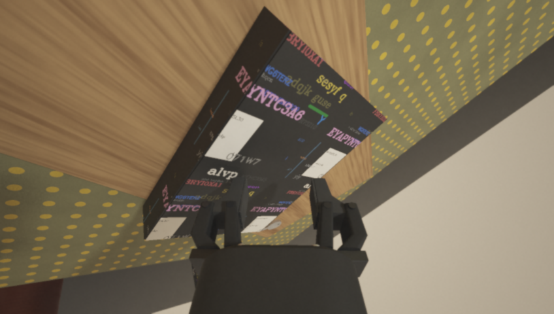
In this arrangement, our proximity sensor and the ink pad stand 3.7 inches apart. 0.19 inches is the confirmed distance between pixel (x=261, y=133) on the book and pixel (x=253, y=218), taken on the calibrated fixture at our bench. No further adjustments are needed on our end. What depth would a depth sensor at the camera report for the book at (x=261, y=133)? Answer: The camera is 5.2 inches from the book at (x=261, y=133).
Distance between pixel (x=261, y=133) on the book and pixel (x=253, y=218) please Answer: 0.19 inches can't be right. It looks like about 4.7 inches.
